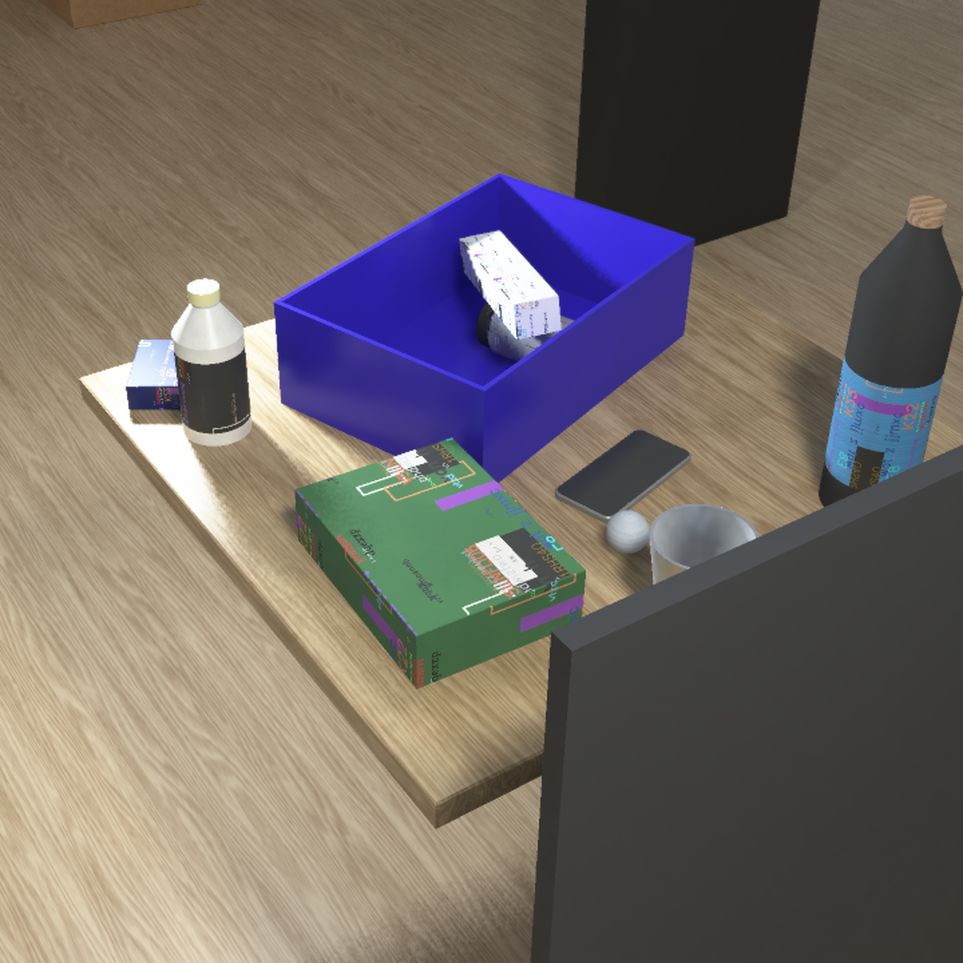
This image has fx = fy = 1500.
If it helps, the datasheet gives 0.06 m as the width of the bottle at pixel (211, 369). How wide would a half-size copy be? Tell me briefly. It works out to 0.03 m.
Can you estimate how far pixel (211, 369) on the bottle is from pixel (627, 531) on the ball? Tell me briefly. Straight line: 0.38 m.
